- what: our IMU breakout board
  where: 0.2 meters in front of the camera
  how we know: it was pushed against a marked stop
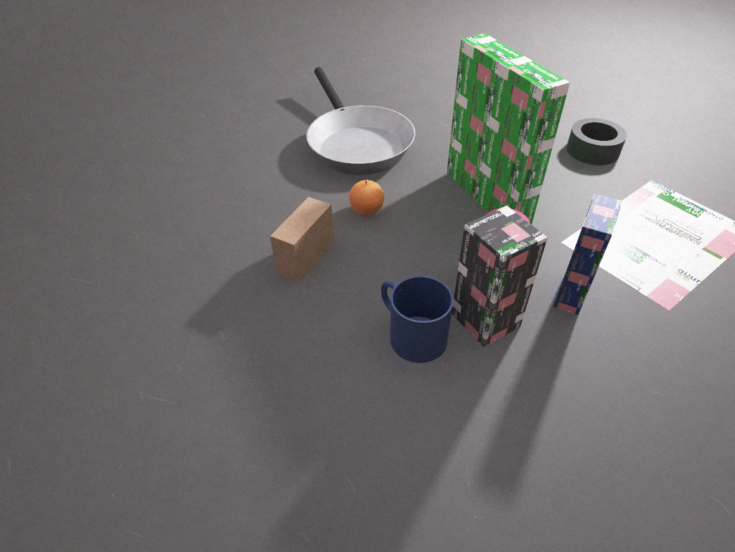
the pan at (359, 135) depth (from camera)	1.211 meters
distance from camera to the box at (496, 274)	0.684 meters
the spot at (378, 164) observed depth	1.076 meters
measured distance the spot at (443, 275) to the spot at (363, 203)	0.208 meters
